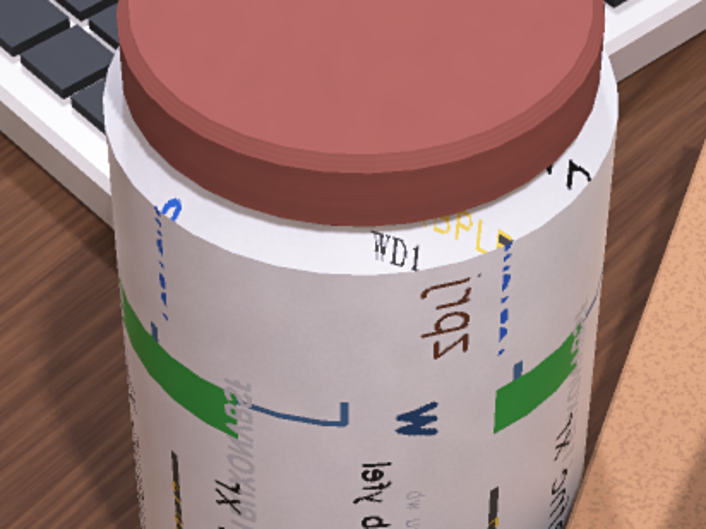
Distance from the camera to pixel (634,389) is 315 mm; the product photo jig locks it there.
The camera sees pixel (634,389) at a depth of 315 mm.
